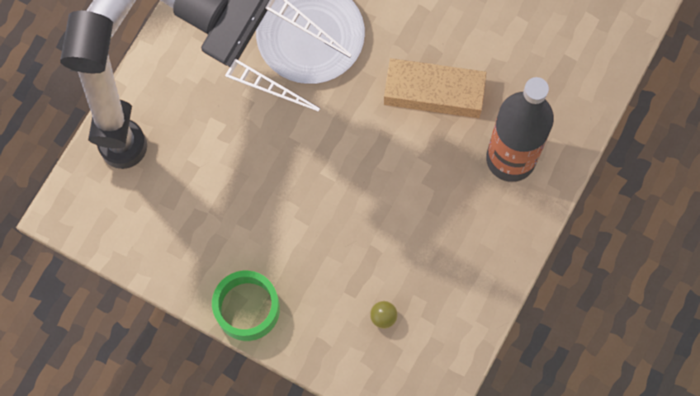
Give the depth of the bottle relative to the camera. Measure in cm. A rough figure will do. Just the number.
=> 179
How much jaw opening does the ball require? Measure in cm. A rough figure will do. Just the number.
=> 4
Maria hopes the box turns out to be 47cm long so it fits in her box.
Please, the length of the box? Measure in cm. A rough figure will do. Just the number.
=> 14
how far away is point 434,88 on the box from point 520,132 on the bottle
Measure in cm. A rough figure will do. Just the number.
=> 23
